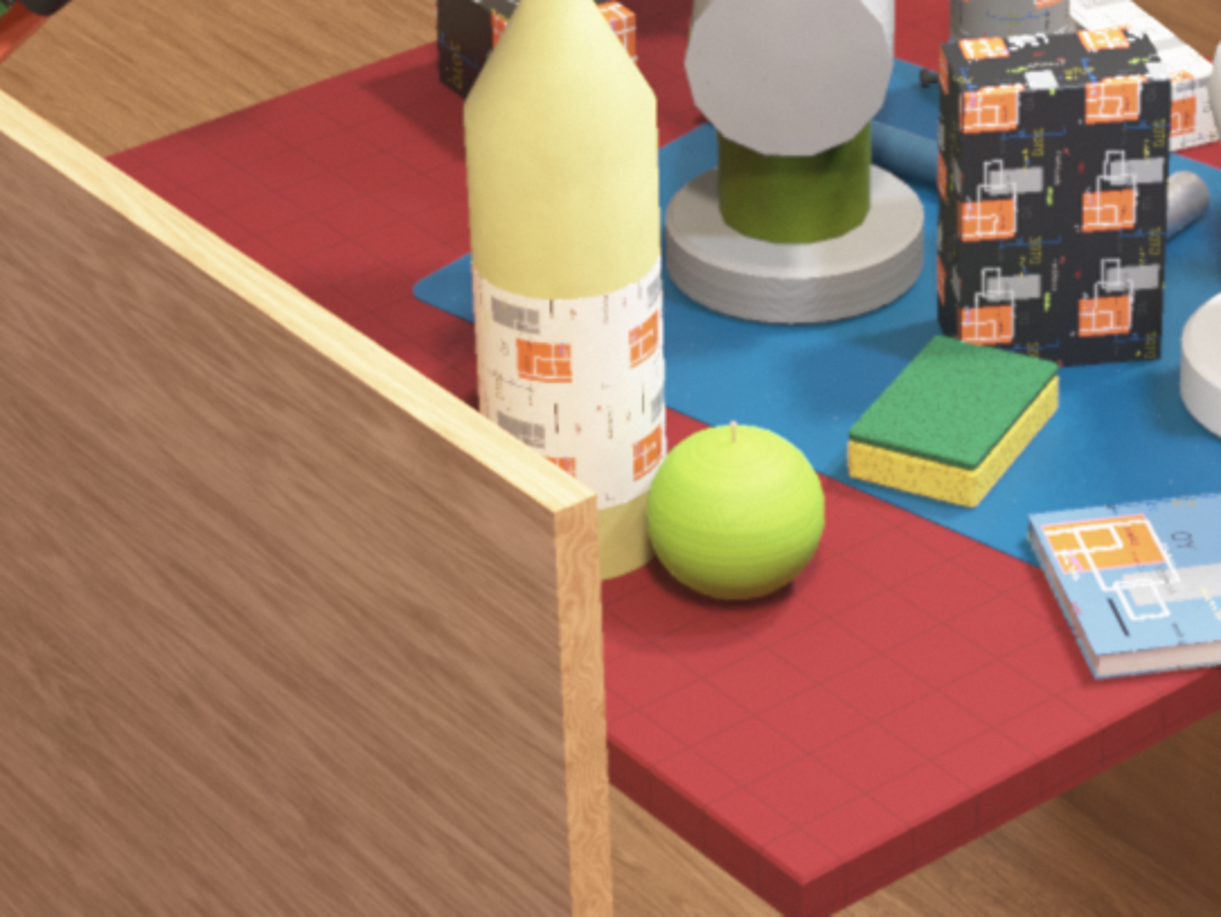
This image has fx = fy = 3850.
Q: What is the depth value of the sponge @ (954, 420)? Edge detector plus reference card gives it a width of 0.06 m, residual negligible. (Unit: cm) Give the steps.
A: Real size ≈ 6.0 cm, as given
Edge pixels: (875, 401), (1031, 440)
Apparent size = √((1031 - 875)² + (440 - 401)²) = 161 px
Depth = focal length · real size / apparent size = 3850 · 6.0 / 161 = 143.5 cm
